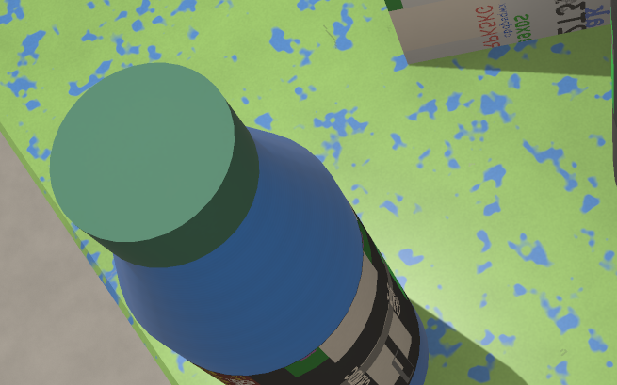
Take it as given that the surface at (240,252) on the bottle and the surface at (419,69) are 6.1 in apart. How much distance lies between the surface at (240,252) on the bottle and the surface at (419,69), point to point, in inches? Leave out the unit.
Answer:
6.1
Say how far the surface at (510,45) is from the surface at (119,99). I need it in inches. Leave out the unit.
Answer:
6.8
